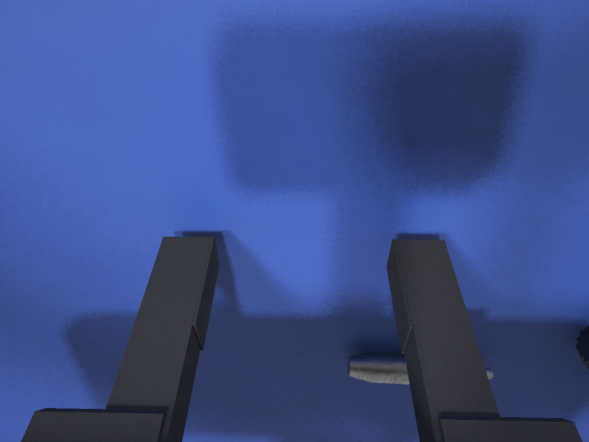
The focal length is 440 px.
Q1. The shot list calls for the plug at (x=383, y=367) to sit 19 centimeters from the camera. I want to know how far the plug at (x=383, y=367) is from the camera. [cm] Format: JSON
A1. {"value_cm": 13.5}

